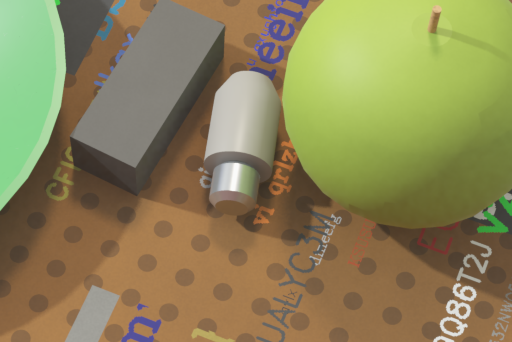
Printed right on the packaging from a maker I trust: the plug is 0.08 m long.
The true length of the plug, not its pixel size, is 0.08 m.
